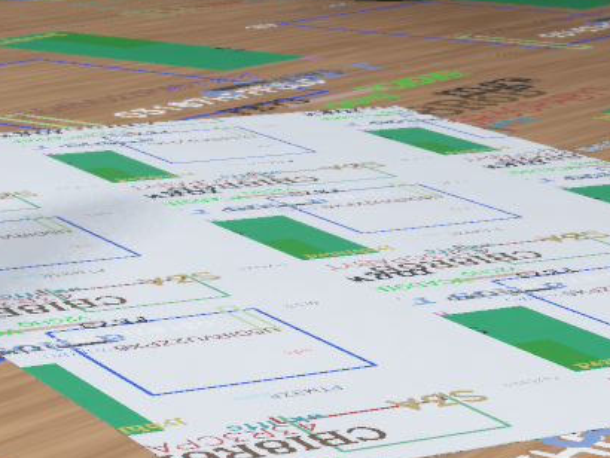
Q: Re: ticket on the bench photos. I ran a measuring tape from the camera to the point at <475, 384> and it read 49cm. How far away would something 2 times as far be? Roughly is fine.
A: 98cm
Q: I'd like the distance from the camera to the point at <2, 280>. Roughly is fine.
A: 58cm
